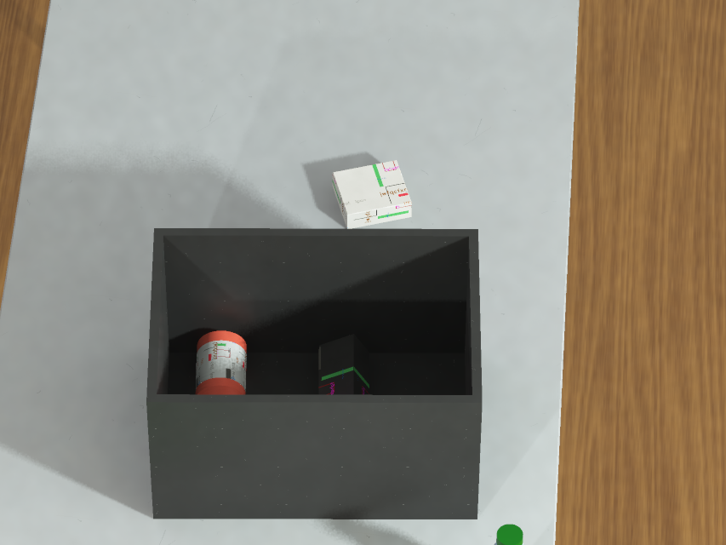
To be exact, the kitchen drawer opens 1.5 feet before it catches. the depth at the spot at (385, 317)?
Looks like 16 feet.
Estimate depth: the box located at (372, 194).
Roughly 17 feet.
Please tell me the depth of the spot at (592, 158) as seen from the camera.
Close to 20 feet.
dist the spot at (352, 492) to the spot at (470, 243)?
That's roughly 1 foot.
